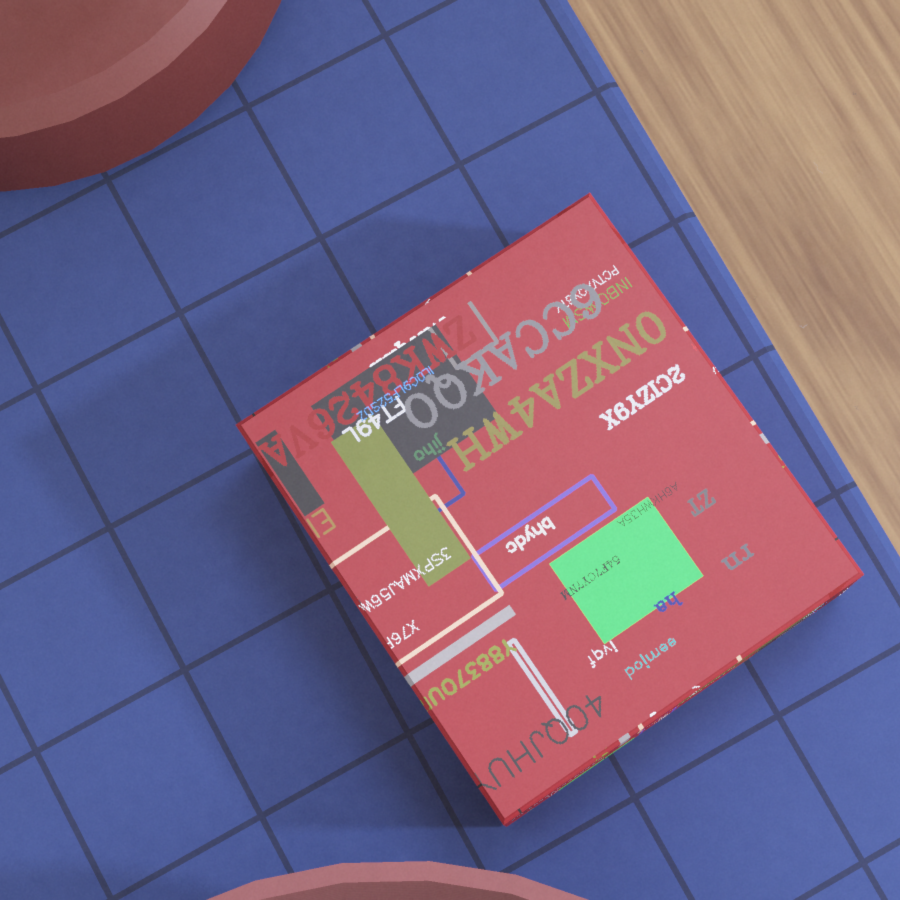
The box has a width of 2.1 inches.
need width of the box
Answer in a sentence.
The box measures 2.1 inches across.
